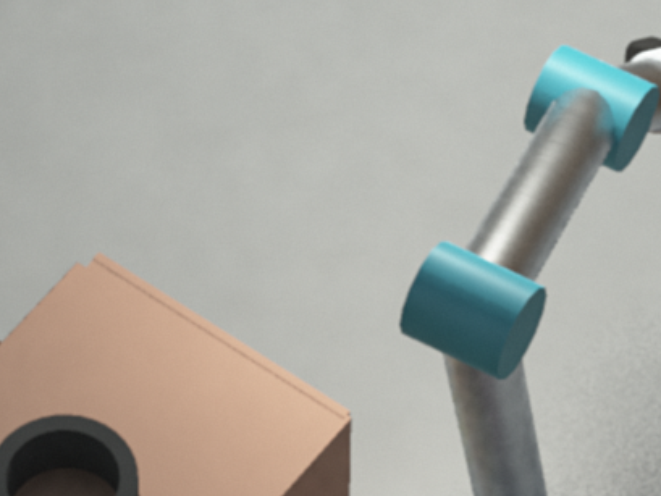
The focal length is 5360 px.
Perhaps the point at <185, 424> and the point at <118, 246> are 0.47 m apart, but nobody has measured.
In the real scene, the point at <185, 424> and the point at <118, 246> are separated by 0.63 m, point to point.
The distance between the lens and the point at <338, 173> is 4.28 m.
